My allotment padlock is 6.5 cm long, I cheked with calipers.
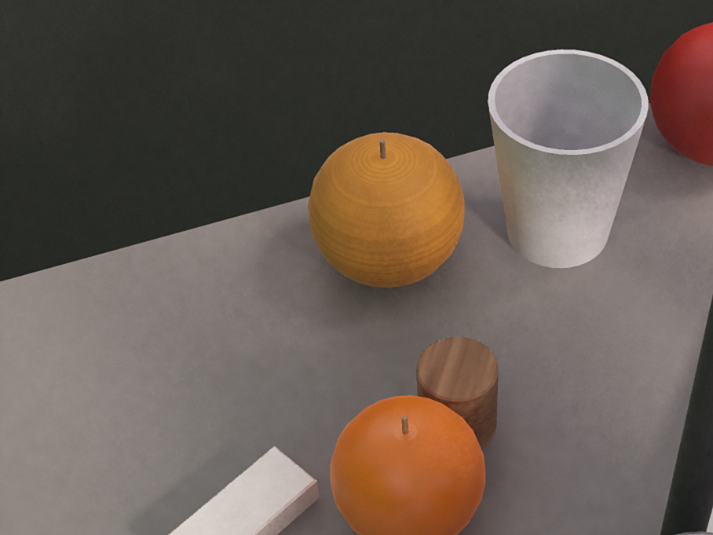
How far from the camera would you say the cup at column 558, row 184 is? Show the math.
Real size ≈ 10.4 cm
Edge pixels: (520, 254), (584, 51)
Apparent size = √((584 - 520)² + (254 - 51)²) = 213 px
Focal length ≈ 1320 px
Depth = focal length · real size / apparent size = 1320 · 10.4 / 213 = 64.5 cm
